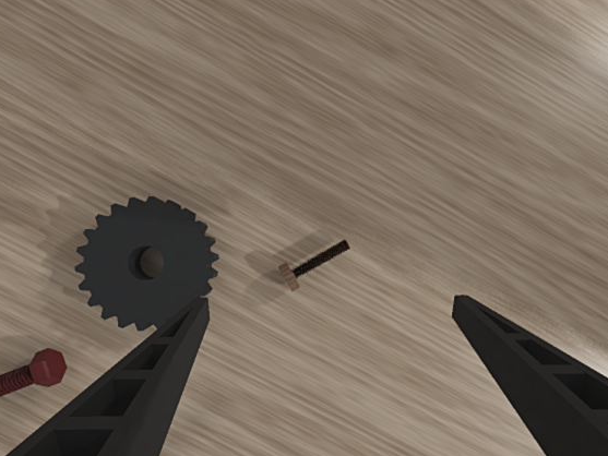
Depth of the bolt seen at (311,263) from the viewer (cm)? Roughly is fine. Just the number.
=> 15
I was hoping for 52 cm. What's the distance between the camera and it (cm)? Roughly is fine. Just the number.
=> 15
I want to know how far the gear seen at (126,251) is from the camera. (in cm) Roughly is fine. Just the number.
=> 14
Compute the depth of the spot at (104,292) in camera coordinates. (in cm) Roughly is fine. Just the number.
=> 14
